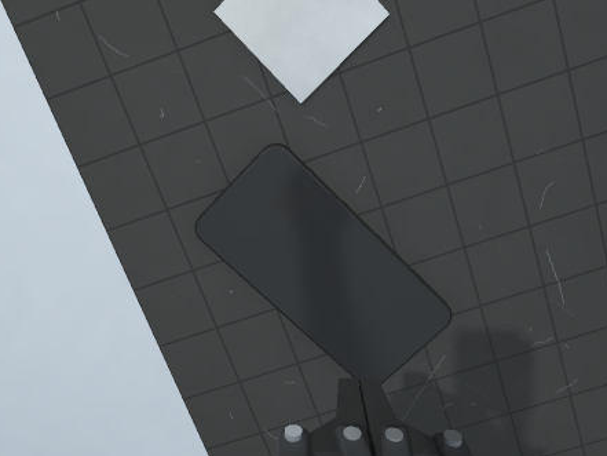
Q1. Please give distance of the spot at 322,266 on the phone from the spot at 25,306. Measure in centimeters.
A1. It comes to 106.7 centimetres.

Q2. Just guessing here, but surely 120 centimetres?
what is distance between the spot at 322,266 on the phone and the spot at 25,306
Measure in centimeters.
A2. That's roughly 106.7 centimetres.

